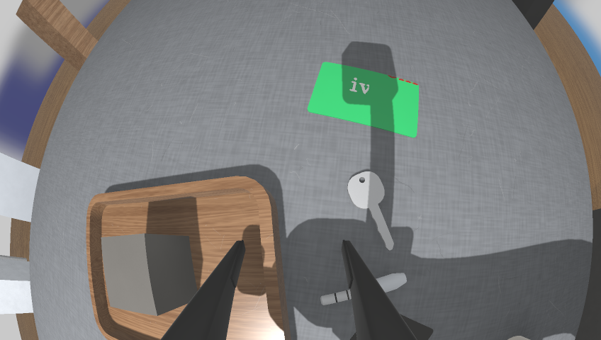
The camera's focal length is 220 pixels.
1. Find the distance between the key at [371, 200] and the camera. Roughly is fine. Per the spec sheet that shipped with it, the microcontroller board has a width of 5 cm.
That's 14 cm.
